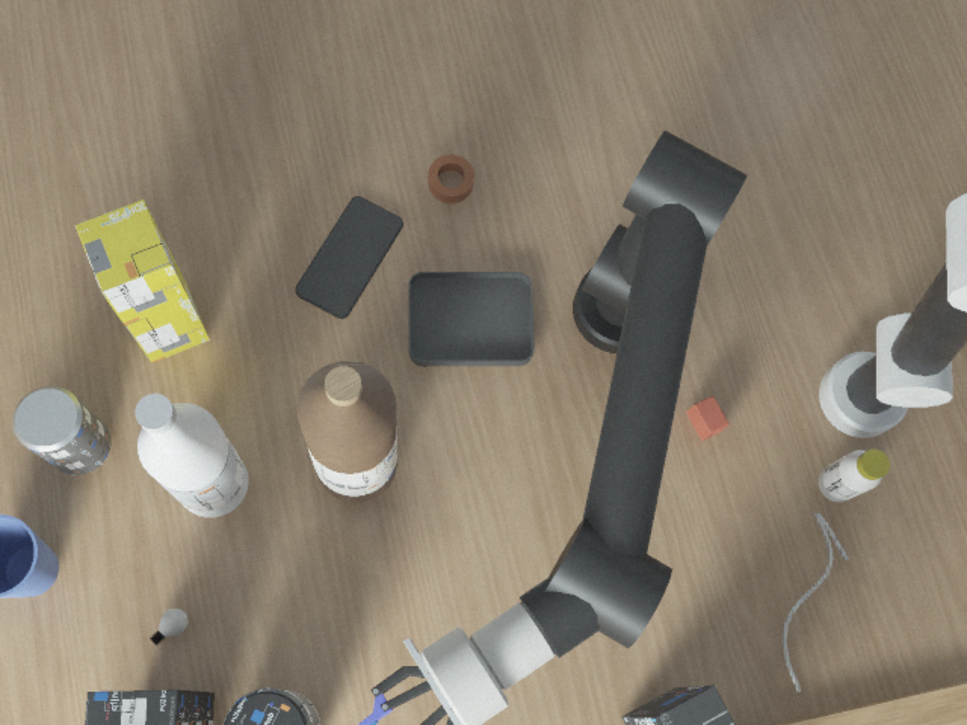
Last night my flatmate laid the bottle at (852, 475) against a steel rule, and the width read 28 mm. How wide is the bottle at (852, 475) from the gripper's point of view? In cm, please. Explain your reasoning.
Actual span = 2.8 cm (given)
So the width is 2.8 cm.
